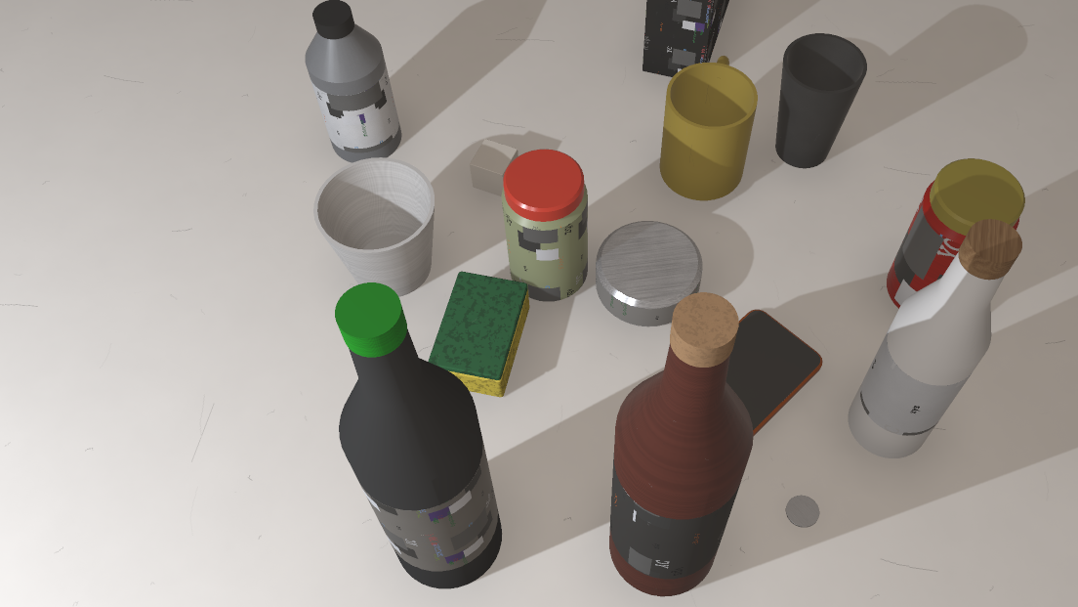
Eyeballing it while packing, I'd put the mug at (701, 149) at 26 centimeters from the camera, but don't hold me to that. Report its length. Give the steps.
Depth: about 84.0 cm
Endpoints: (702, 199), (715, 63)
Apparent size = sqrt((715 - 702)^2 + (199 - 63)^2) = 137 px
Focal length: about 1000 px
Physical size = depth * apparent size / focal length = 84.0 * 137 / 1000 = 11.5 cm
